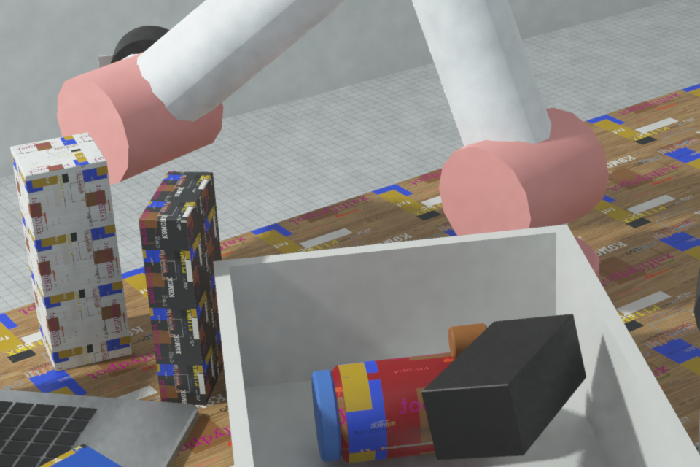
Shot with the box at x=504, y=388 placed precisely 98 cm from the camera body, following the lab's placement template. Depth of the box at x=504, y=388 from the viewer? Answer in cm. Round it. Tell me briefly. You said it's 98 cm.
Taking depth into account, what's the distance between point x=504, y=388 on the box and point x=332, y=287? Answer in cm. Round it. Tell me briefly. 26 cm
